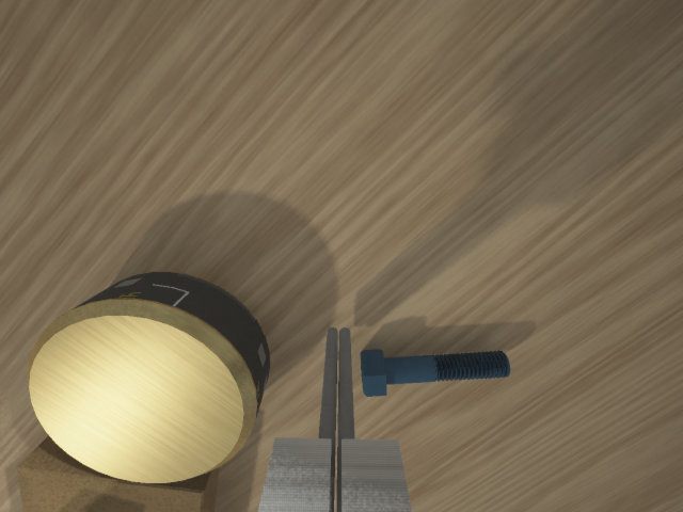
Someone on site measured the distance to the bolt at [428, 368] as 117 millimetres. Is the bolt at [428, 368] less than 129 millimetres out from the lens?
yep

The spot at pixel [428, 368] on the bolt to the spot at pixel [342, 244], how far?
56 millimetres

